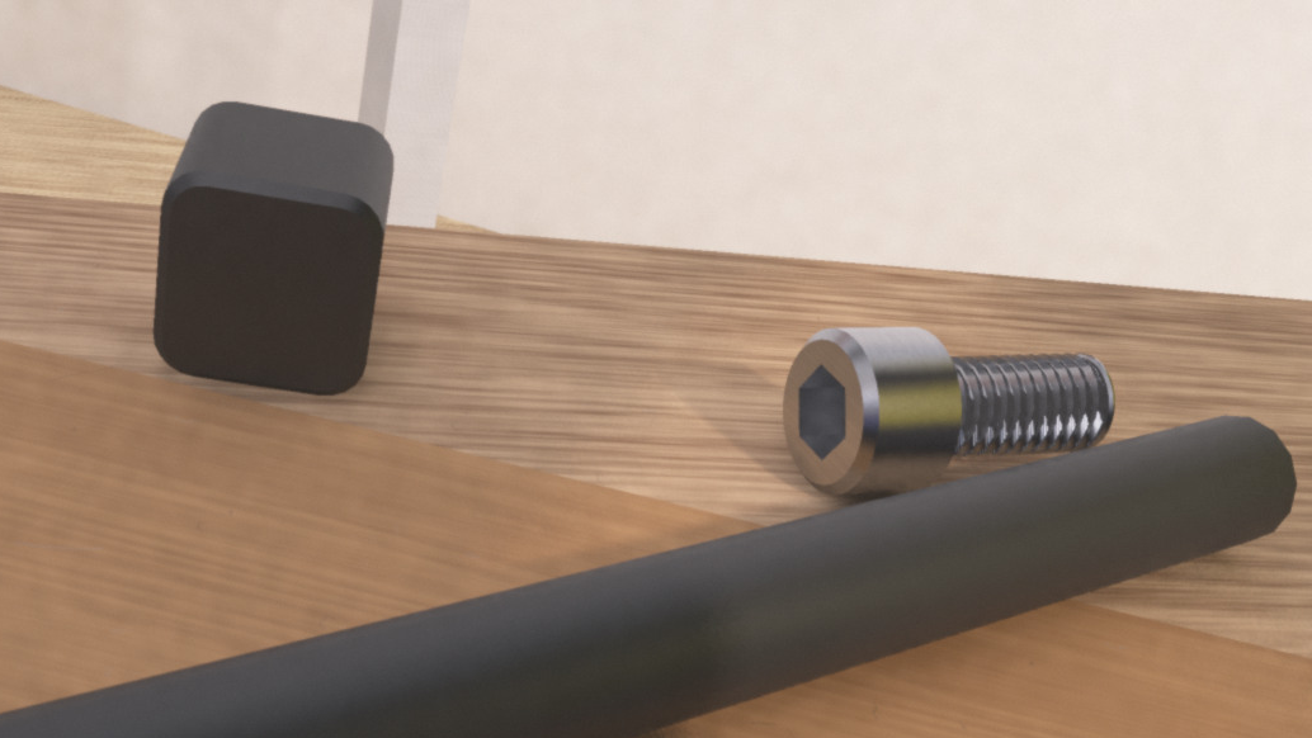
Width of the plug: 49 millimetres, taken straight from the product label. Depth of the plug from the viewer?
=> 381 millimetres
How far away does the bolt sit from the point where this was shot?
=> 391 millimetres
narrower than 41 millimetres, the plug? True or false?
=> False
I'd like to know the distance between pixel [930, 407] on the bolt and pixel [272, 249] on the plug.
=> 153 millimetres
